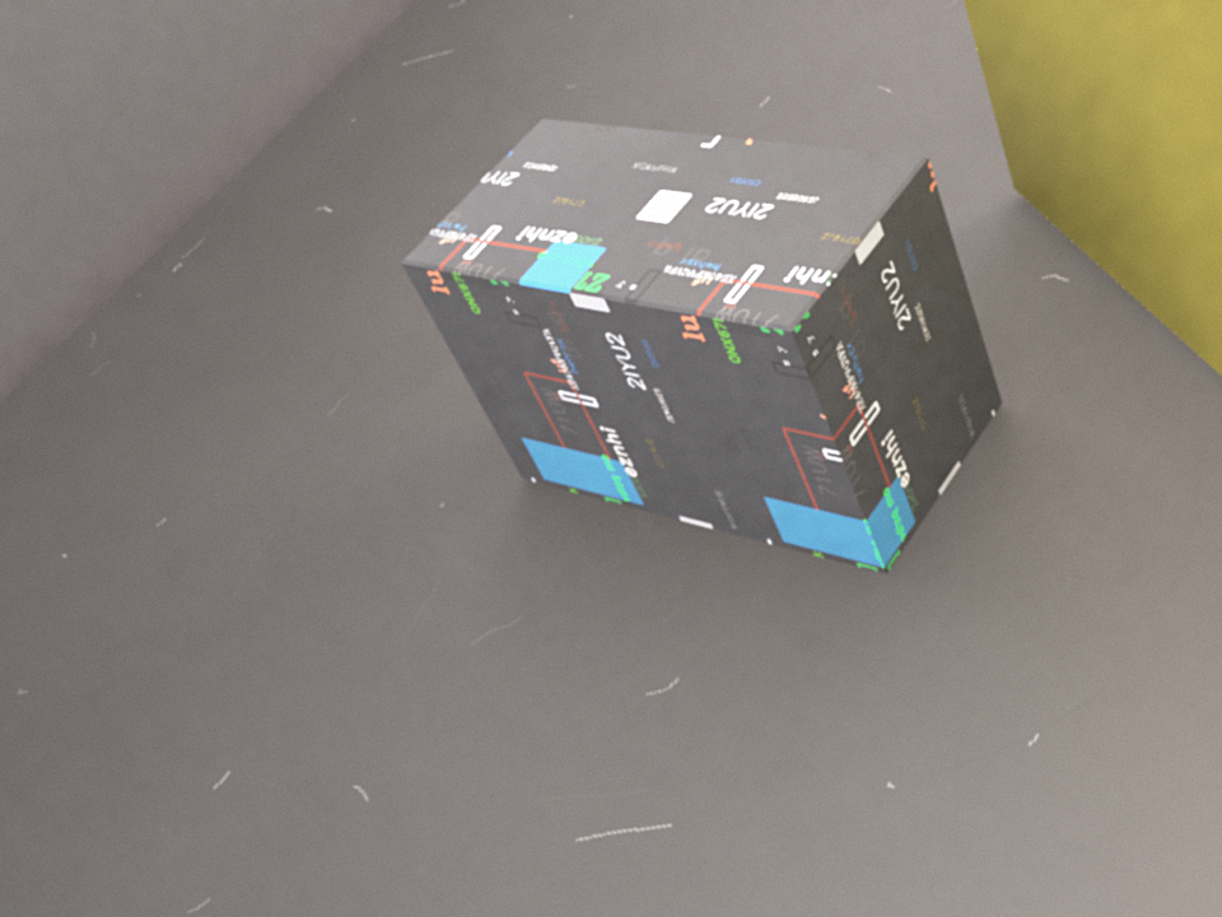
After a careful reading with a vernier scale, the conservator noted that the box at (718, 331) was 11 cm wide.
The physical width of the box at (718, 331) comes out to 11 cm.
